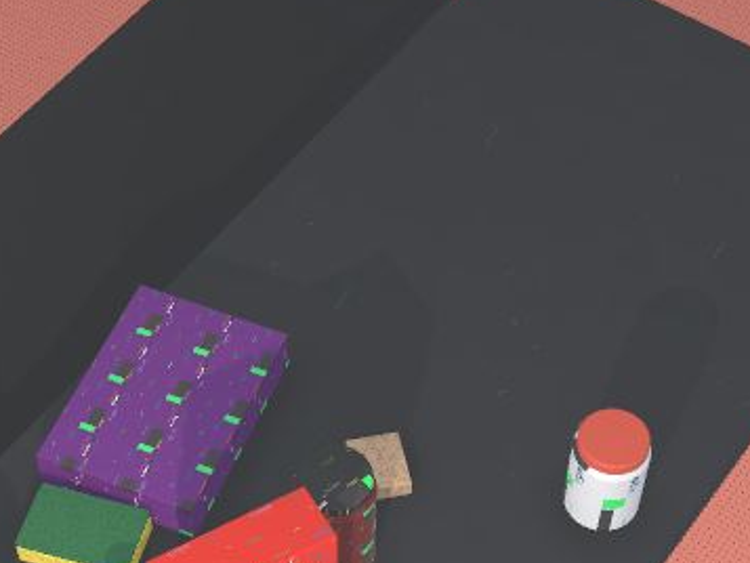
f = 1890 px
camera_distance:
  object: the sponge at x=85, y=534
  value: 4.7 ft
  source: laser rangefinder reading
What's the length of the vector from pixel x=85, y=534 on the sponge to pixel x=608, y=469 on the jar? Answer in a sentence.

A string stretched from pixel x=85, y=534 on the sponge to pixel x=608, y=469 on the jar would measure 1.3 ft.

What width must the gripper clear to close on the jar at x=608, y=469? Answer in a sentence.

The physical width of the jar at x=608, y=469 comes out to 0.2 ft.

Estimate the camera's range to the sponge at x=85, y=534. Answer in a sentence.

The range from the camera to the sponge at x=85, y=534 is 4.7 ft.

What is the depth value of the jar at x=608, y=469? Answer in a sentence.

Measured from the camera, the jar at x=608, y=469 is 4.6 ft away.

